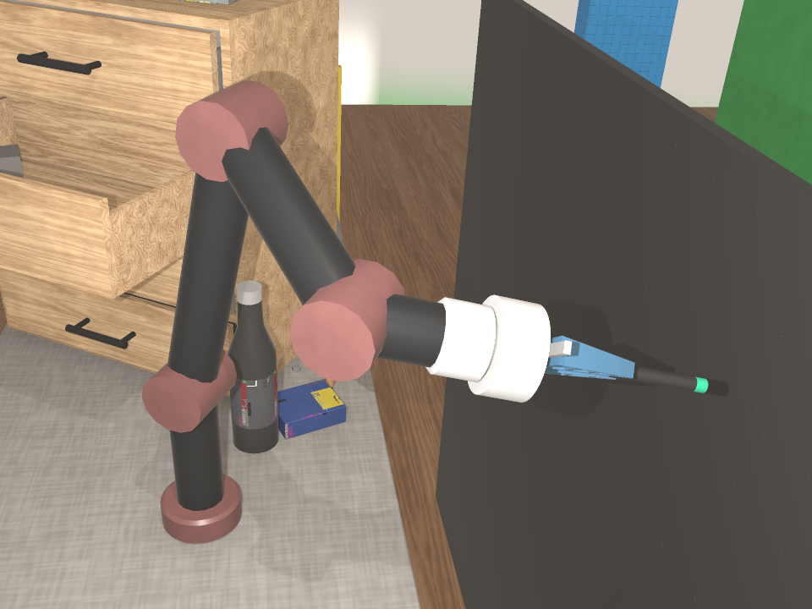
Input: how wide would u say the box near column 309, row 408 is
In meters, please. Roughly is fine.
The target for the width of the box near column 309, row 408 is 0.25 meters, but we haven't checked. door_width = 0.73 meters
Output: 0.09
